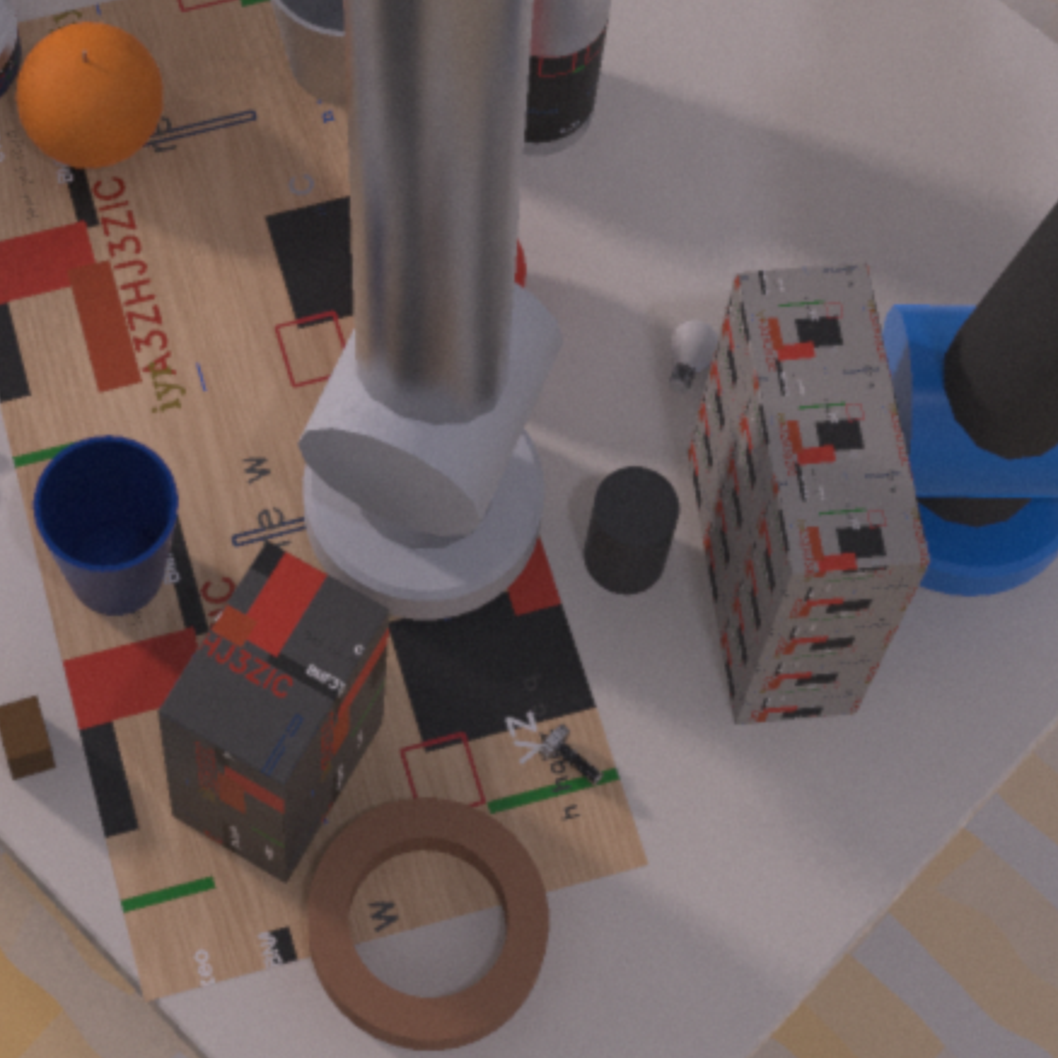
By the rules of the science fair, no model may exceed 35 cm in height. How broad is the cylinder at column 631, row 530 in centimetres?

4

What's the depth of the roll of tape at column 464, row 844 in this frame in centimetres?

147

